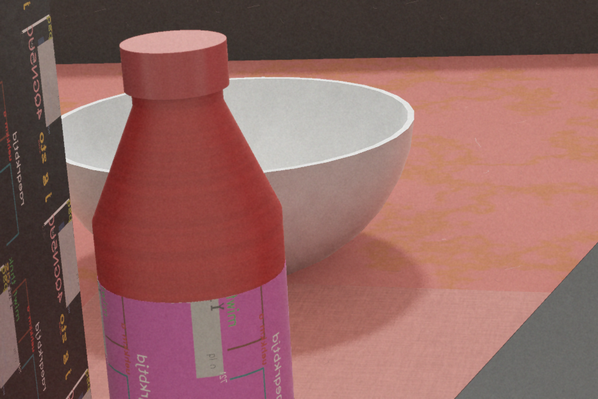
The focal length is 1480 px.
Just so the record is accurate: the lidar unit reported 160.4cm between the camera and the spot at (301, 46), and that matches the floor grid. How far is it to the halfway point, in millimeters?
That comes to 802mm.
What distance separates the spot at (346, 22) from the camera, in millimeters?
Depth: 1588mm.
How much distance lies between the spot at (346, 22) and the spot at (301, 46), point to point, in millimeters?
I get 55mm.
